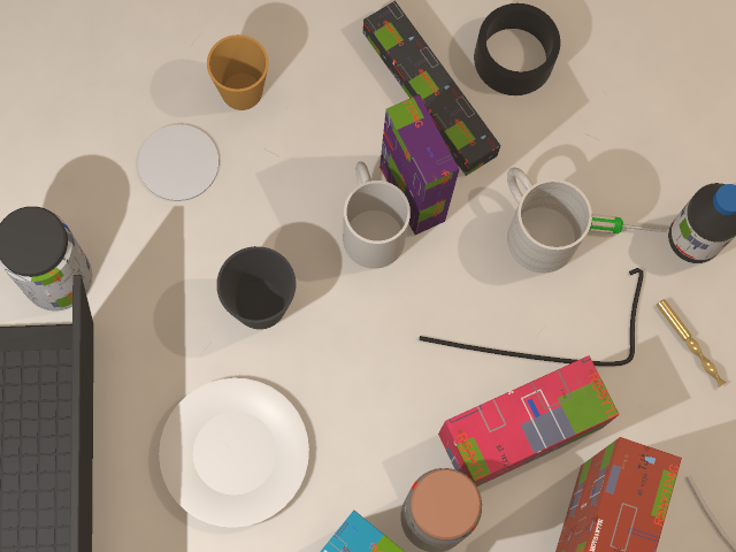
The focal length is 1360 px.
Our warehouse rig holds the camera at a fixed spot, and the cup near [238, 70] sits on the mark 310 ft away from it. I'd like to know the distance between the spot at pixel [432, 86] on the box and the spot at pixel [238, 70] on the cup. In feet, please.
about 0.7 ft
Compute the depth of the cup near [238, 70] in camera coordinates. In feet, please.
It looks closer to 5.1 ft, so I'd double-check that 310 ft.
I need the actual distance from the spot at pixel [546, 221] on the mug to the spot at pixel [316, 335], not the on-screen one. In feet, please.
about 0.9 ft
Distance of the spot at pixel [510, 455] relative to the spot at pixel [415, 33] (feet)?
about 1.6 ft
